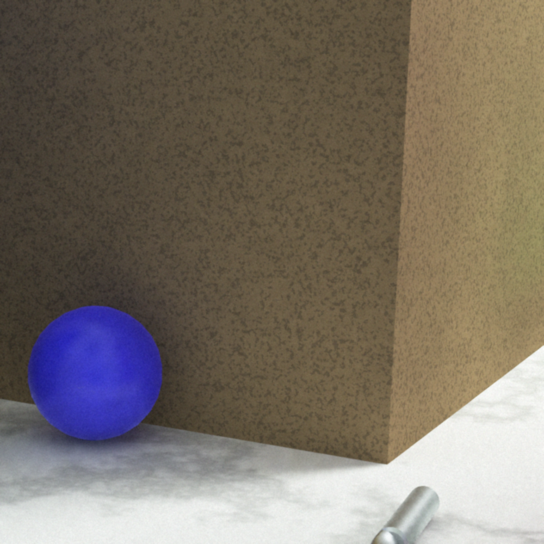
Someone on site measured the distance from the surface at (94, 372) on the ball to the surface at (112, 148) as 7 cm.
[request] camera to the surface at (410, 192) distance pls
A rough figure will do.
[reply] 41 cm
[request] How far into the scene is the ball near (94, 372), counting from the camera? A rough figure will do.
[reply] 41 cm
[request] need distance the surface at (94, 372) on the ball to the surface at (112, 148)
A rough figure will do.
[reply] 7 cm
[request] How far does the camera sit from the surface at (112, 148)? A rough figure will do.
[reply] 44 cm
